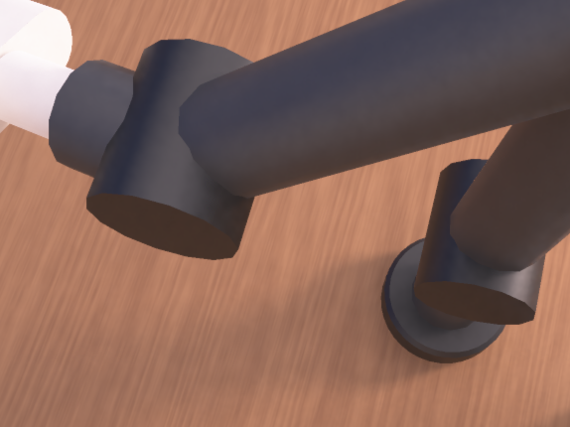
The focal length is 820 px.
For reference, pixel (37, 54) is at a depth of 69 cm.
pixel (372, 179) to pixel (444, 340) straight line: 24 cm.
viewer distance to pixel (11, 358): 98.8 cm.
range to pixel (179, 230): 58.8 cm.
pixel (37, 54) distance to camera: 69 cm.
